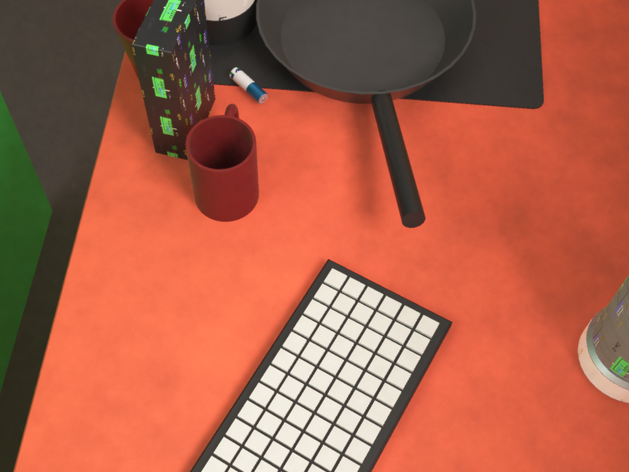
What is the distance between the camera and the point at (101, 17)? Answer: 209.9 cm.
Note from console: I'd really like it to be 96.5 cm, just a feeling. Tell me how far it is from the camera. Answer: 209.9 cm.
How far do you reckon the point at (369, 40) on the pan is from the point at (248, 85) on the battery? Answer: 15.3 cm.
